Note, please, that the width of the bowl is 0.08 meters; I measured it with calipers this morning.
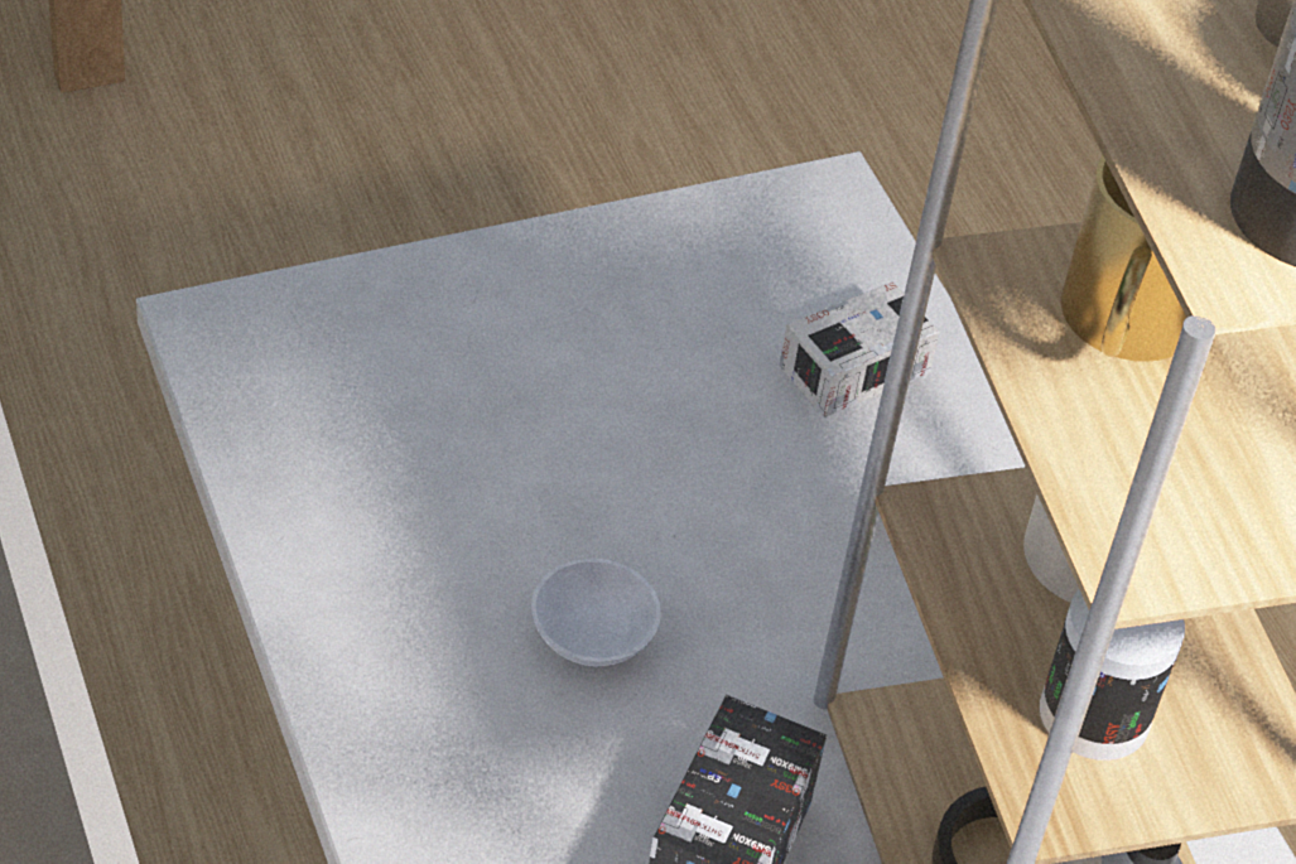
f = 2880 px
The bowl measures 0.08 meters across.
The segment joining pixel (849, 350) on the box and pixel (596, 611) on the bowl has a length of 0.26 meters.
